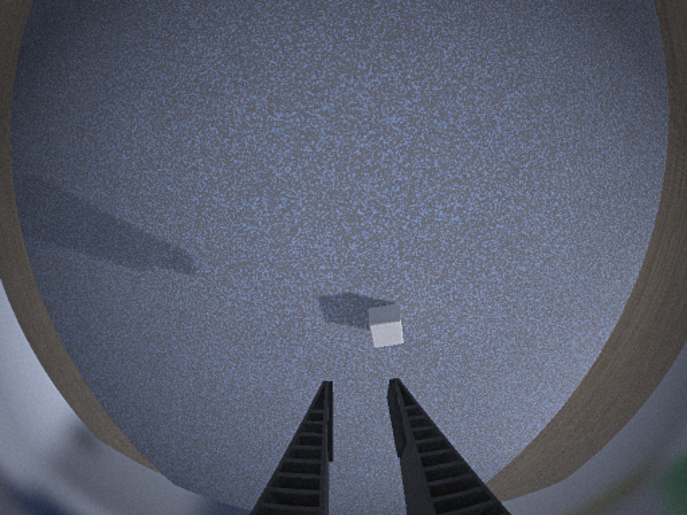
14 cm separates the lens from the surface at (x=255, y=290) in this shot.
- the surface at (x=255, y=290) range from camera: 14 cm
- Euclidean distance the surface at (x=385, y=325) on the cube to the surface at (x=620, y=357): 196.8 cm
